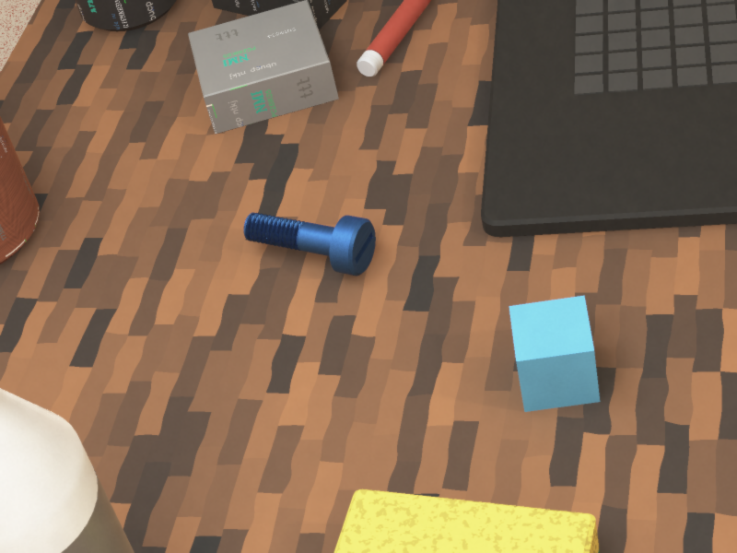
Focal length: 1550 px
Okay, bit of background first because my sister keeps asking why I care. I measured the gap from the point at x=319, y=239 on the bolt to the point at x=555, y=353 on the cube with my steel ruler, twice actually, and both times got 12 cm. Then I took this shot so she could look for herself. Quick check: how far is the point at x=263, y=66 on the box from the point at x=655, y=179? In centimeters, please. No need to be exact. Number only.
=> 18
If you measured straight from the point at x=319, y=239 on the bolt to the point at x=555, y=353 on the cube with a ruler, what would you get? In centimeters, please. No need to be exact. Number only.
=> 12
